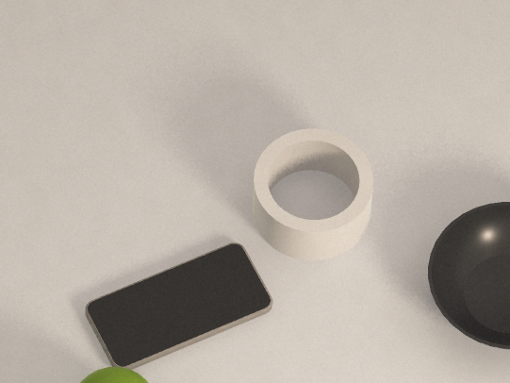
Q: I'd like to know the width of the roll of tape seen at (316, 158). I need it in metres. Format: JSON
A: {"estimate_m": 0.1}
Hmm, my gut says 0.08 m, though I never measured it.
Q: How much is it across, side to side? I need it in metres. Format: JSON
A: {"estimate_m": 0.1}
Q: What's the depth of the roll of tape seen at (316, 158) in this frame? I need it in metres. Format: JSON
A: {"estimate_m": 3.12}
